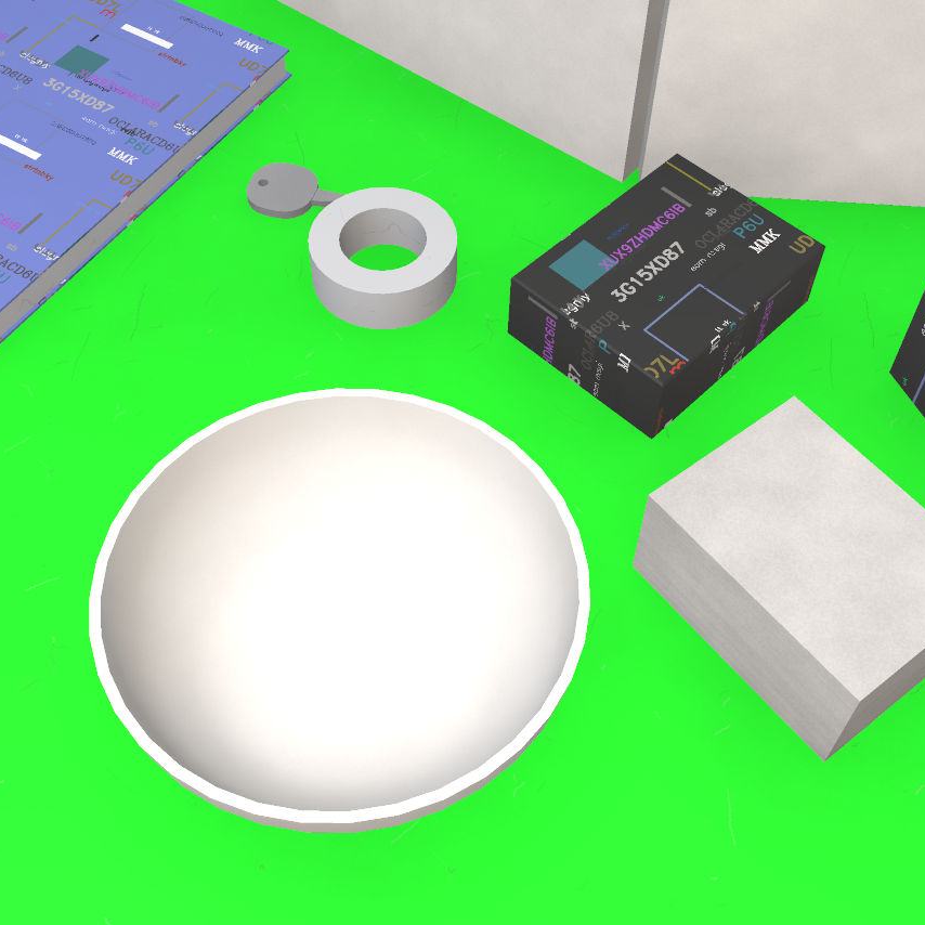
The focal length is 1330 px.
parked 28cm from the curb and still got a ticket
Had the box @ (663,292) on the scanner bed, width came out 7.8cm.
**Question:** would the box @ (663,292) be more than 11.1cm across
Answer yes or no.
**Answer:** no

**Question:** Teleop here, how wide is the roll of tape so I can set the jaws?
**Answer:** ~4.3cm

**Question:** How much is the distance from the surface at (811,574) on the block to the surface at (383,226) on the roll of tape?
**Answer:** ~17.6cm

